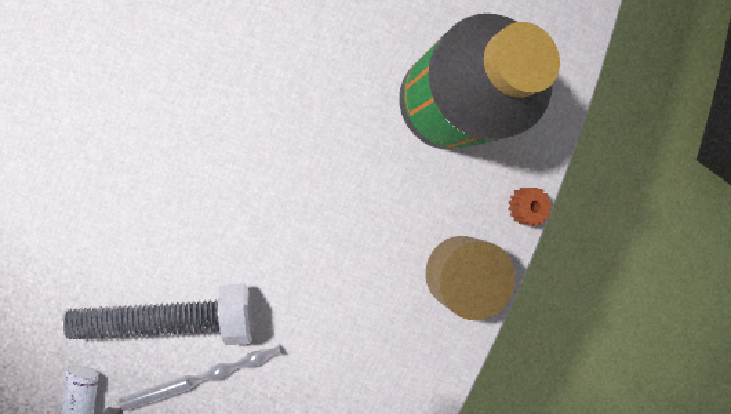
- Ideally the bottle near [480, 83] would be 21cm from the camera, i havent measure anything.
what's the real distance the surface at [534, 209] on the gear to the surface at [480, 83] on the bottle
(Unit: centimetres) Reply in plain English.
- I get 13.1 centimeters.
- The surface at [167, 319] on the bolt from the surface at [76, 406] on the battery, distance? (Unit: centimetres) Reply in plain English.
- About 8.6 centimeters apart.
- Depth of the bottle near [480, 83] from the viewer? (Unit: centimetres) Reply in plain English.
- That's 24 centimeters.
